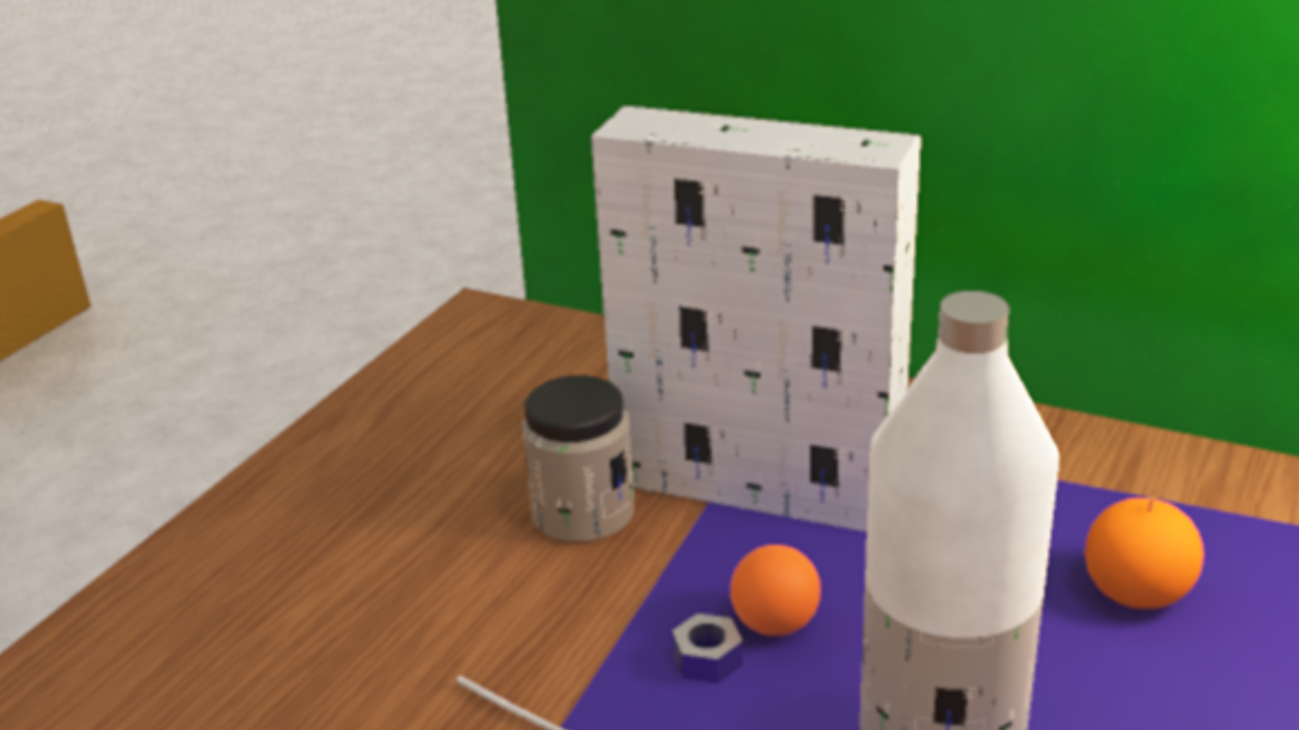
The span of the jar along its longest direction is 11.5 centimetres.
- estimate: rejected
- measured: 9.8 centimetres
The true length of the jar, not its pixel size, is 9.8 centimetres.
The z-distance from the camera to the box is 83.2 centimetres.
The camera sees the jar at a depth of 85.3 centimetres.
